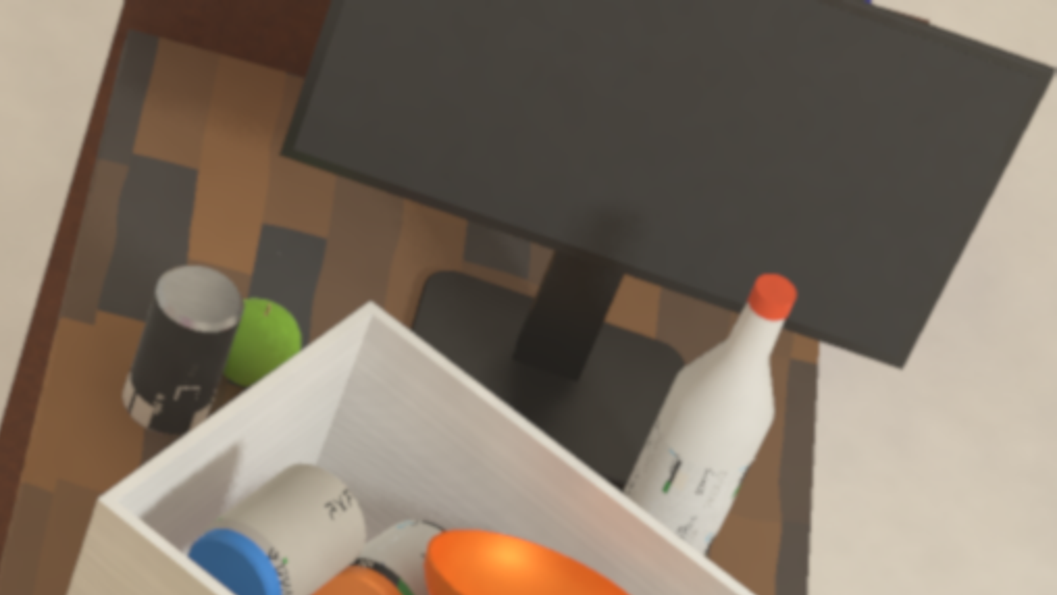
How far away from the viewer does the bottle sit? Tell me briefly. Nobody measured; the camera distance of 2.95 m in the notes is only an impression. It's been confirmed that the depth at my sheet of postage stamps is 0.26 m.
The camera sees the bottle at a depth of 2.98 m.
